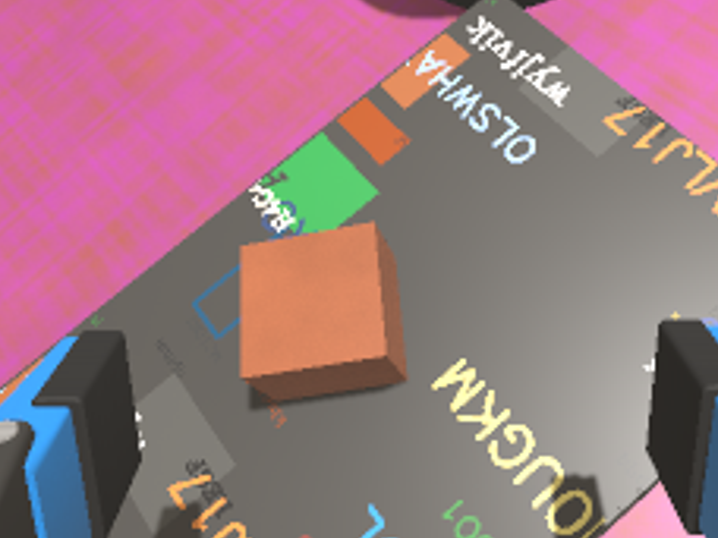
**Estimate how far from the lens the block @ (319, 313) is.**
The camera is 23.4 centimetres from the block @ (319, 313).

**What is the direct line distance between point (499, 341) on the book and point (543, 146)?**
About 6.6 centimetres, straight-line.

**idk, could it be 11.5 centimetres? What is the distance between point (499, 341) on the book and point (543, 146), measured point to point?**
6.6 centimetres

